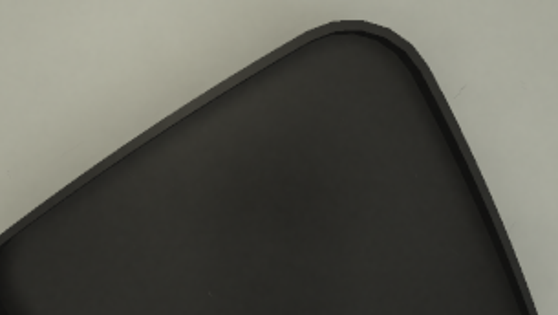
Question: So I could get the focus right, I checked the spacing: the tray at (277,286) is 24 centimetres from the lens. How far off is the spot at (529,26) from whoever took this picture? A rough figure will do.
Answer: 23 centimetres from the camera.

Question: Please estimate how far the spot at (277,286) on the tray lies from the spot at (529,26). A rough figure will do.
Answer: It comes to 18 centimetres.

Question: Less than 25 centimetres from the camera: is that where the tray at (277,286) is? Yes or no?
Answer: Yes

